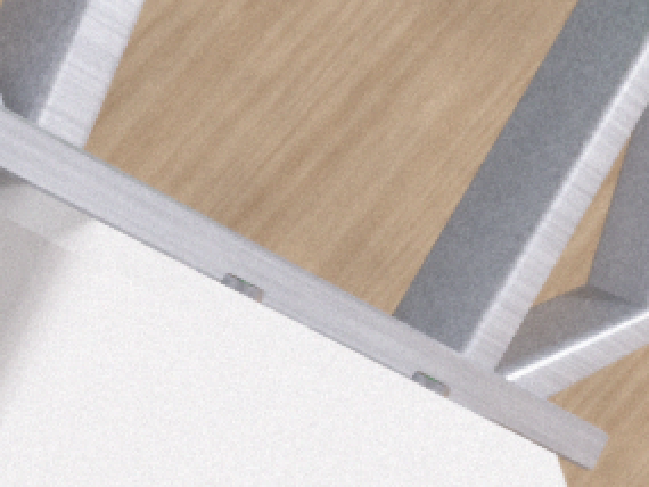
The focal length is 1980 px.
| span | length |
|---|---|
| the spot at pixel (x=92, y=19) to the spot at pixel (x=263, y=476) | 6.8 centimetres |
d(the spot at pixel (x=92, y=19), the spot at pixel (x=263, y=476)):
6.8 centimetres
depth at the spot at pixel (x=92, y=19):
26.9 centimetres
